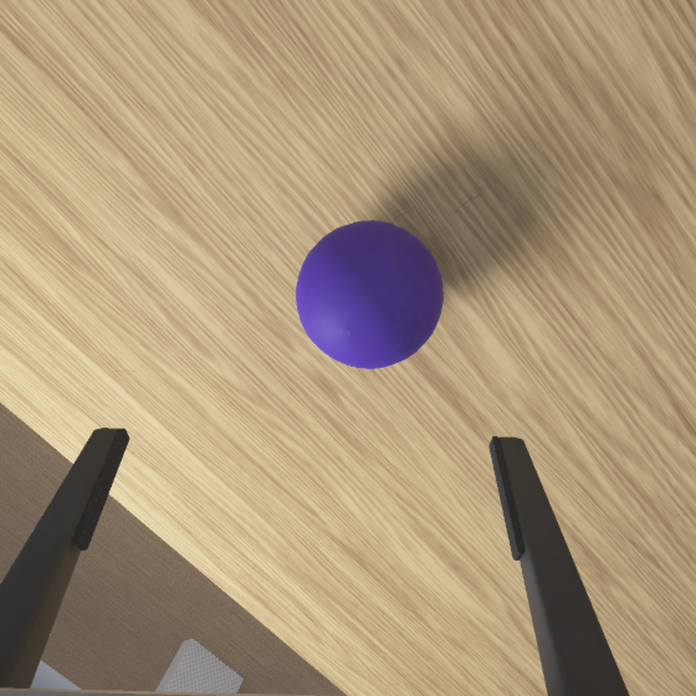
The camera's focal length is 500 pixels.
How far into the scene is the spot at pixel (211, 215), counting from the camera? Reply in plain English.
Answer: The camera is 0.271 m from the spot at pixel (211, 215).
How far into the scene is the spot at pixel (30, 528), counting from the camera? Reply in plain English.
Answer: 2.394 m from the camera.
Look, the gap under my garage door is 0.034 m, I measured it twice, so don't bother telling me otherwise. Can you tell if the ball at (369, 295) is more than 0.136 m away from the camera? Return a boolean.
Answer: True
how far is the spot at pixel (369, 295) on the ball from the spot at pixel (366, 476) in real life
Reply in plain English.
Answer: Close to 0.187 m.
